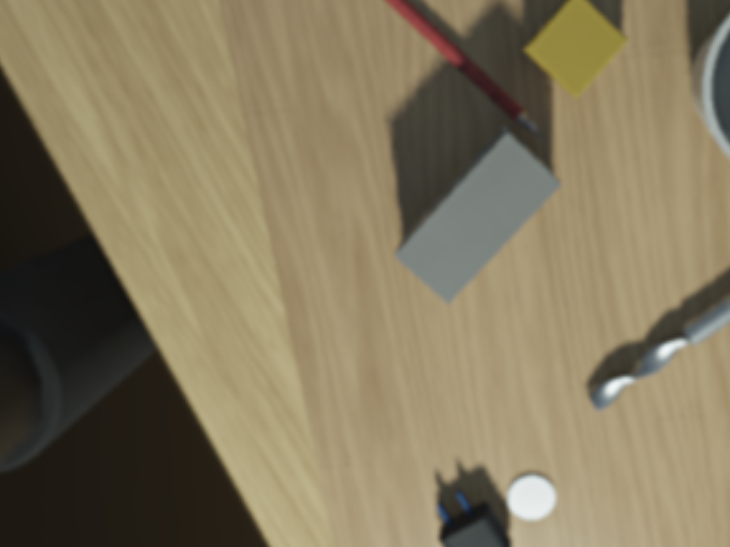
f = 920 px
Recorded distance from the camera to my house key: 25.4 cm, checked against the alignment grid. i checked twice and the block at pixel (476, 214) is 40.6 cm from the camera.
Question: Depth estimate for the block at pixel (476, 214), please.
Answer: 40.6 cm

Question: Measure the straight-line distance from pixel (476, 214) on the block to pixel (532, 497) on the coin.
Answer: approx. 16.5 cm

